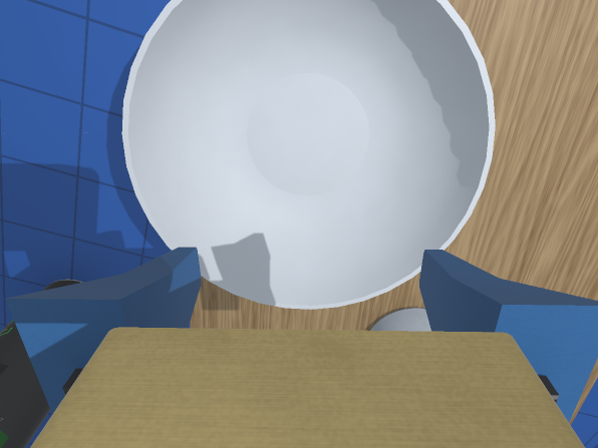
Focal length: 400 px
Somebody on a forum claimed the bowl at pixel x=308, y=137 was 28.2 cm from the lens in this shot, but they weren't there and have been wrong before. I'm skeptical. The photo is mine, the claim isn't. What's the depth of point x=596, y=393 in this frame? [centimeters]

35.3 cm

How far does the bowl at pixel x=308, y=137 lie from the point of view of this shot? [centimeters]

25.2 cm

